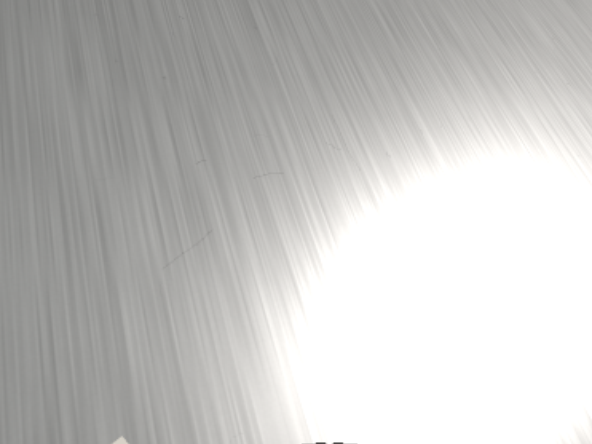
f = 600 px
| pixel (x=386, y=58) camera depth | 229 mm |
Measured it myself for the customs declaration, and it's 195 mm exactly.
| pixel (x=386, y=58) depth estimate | 195 mm |
